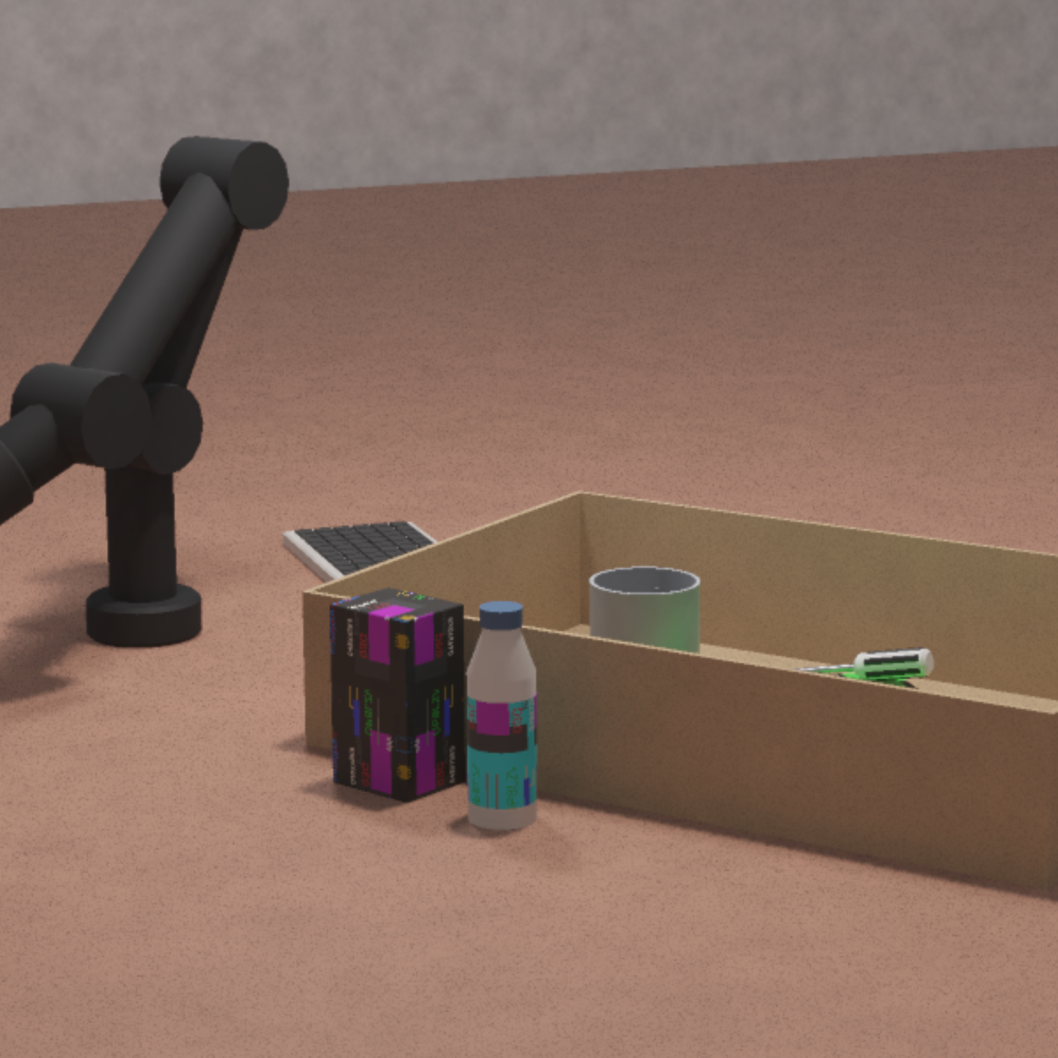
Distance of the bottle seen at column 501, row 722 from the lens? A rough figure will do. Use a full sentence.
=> The camera sees the bottle seen at column 501, row 722 at a depth of 2 m.
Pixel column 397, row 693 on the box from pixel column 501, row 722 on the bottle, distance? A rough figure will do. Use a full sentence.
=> The vector from pixel column 397, row 693 on the box to pixel column 501, row 722 on the bottle has a length of 0.1 m.
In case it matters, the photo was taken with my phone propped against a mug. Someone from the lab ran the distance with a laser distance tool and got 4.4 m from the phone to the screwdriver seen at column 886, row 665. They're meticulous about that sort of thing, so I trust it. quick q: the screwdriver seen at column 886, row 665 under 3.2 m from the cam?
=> No.
